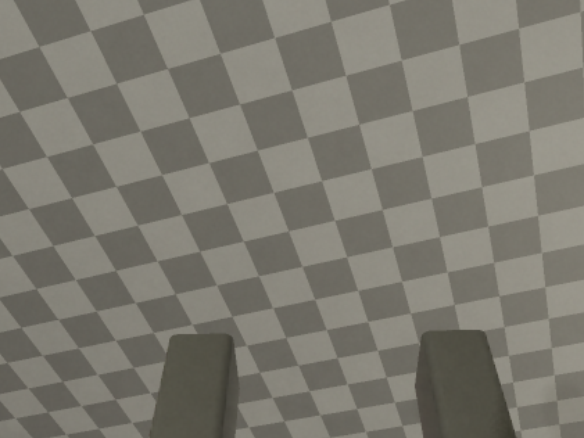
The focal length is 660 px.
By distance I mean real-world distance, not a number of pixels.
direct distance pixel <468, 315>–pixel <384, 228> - 6.2 centimetres.
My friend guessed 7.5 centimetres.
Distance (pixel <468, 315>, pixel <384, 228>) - 6.2 centimetres.
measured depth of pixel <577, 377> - 31.2 centimetres.
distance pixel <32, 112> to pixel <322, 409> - 19.5 centimetres.
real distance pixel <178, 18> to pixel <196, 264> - 10.3 centimetres.
